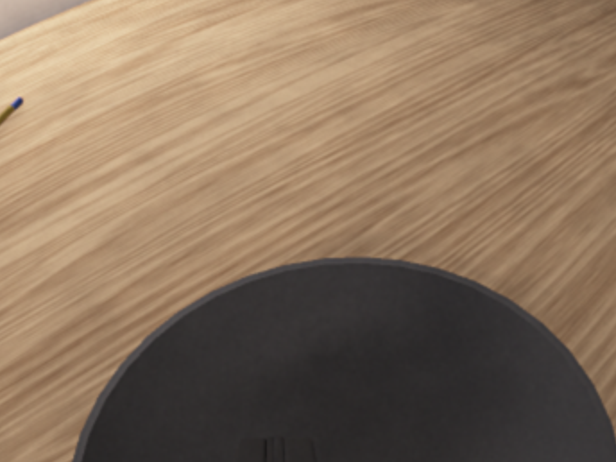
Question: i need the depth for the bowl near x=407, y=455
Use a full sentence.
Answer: The camera is separated from the bowl near x=407, y=455 by 18.3 cm.

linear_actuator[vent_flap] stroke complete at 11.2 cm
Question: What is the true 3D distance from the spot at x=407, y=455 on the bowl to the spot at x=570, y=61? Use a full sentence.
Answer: The direct distance between the spot at x=407, y=455 on the bowl and the spot at x=570, y=61 works out to 33.5 cm.

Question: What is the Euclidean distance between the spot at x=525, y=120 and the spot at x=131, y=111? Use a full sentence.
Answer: As the crow flies, the spot at x=525, y=120 to the spot at x=131, y=111 is 26.7 cm.

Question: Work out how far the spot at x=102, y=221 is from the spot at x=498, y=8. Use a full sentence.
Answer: Between the spot at x=102, y=221 and the spot at x=498, y=8, the distance is 39 cm.

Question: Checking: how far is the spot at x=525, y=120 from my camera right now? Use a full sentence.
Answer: The camera sees the spot at x=525, y=120 at a depth of 33.5 cm.

